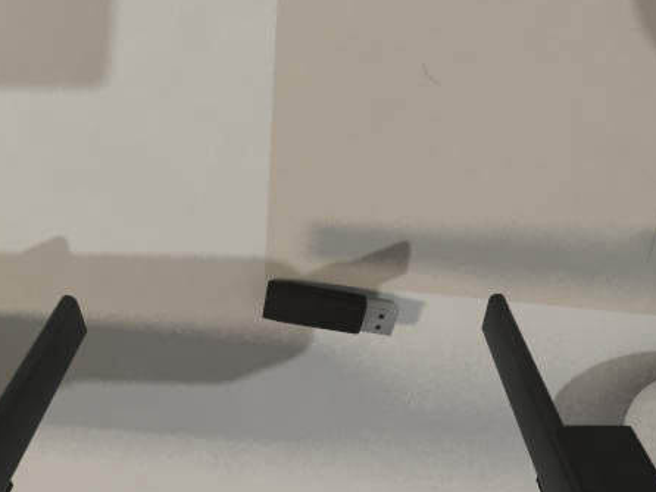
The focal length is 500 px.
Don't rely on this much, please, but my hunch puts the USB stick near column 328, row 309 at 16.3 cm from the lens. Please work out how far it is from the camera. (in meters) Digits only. 0.177
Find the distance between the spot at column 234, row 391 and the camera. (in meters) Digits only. 0.215
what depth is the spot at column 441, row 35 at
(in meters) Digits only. 0.132
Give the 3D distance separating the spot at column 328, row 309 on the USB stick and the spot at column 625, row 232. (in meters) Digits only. 0.101
